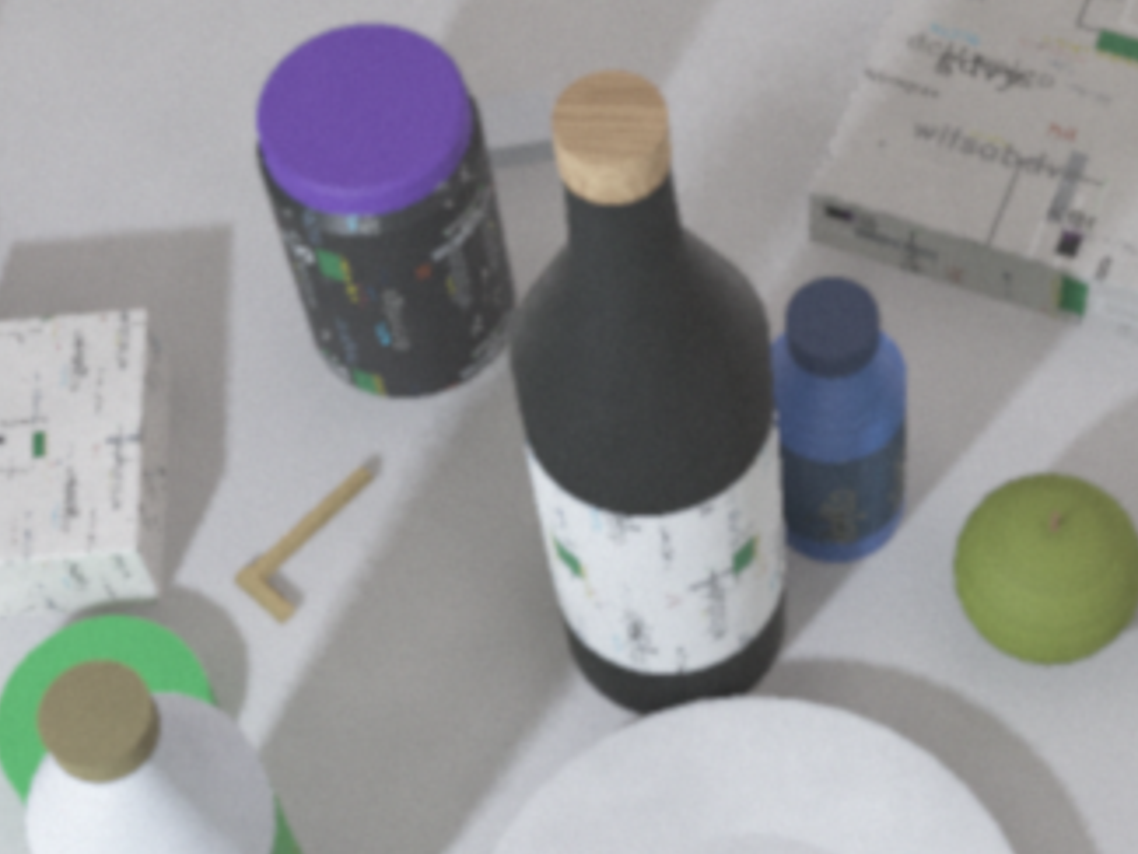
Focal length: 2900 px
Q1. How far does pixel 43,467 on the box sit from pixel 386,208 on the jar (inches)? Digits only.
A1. 6.2

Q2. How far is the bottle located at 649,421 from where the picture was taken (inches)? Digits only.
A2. 31.8

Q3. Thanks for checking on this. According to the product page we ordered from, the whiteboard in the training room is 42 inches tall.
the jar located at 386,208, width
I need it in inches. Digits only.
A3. 2.8

